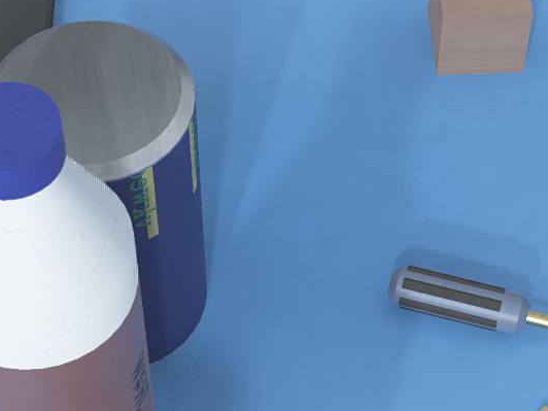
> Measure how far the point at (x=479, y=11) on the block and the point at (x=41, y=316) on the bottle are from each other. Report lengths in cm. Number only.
27
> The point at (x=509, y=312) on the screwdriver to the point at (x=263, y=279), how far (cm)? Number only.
9
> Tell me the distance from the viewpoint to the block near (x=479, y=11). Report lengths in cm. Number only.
69
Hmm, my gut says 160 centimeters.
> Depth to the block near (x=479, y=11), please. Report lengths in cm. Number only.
69
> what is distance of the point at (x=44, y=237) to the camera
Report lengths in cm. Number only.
48
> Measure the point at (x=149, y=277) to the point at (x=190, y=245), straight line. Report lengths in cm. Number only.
2
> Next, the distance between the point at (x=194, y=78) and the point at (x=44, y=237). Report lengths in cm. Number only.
24
